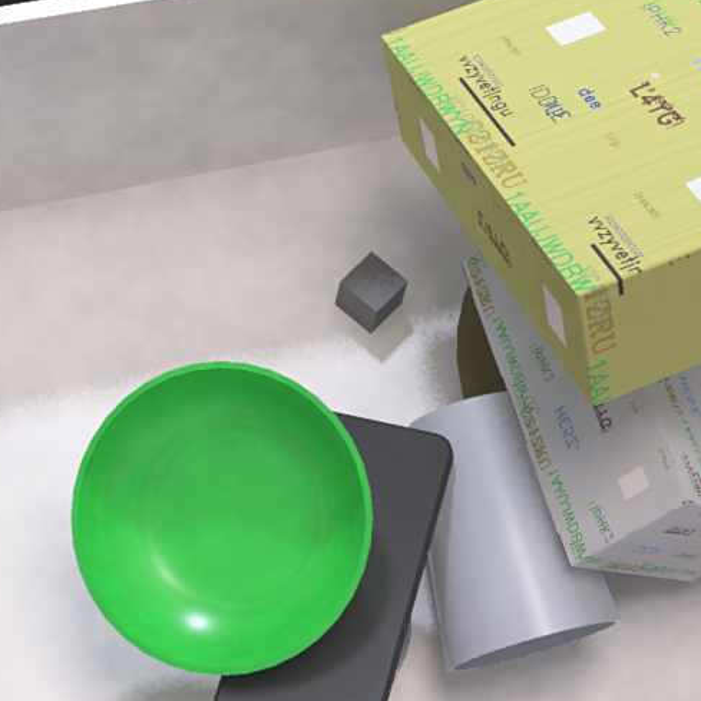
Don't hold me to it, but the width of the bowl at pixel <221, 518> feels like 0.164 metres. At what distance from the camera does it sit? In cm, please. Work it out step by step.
True size ≈ 13.3 cm
Opposite edges: (113, 626), (329, 410)
Apparent size = √((329 - 113)² + (626 - 410)²) = 305 px
Focal length ≈ 1990 px
Depth = focal length × true size / apparent size = 1990 × 13.3 / 305 = 86.8 cm
